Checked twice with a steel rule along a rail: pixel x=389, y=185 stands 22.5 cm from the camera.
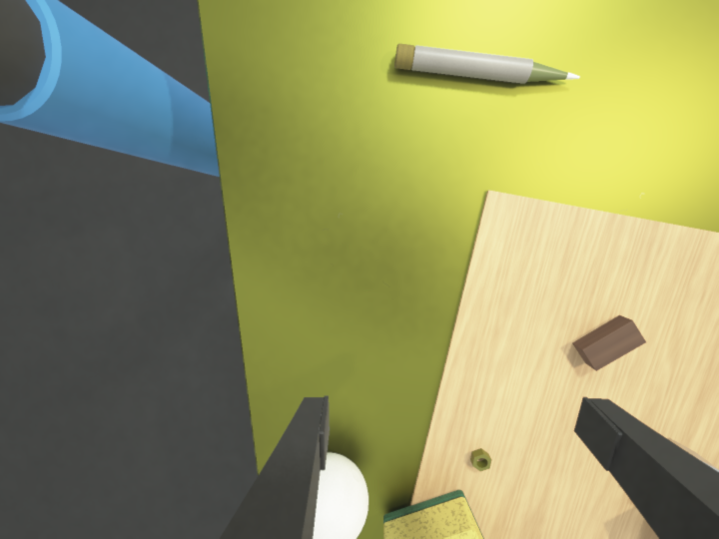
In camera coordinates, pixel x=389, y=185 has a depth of 22.5 cm.
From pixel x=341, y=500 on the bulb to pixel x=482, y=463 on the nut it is 11.1 cm.
